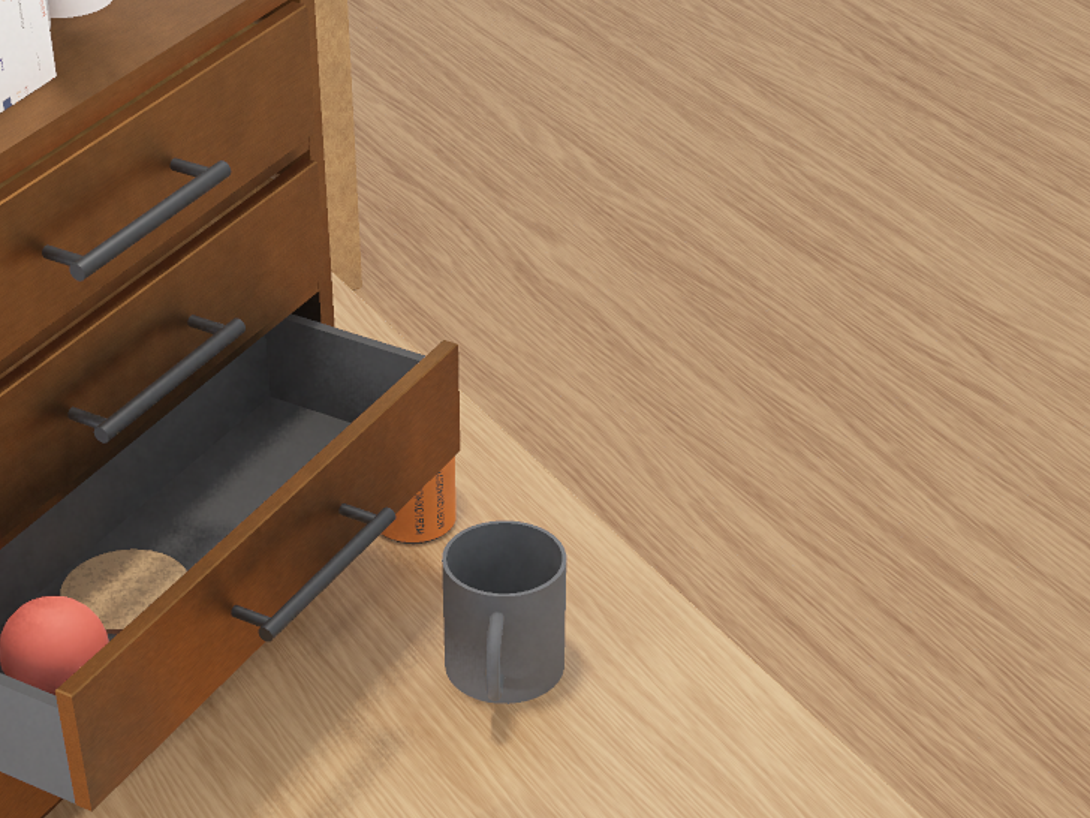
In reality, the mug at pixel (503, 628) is 0.08 m wide.
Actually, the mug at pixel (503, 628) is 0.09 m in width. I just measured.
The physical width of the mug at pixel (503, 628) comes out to 0.09 m.
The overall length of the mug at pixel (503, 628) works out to 0.14 m.
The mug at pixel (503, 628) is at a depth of 1.58 m.
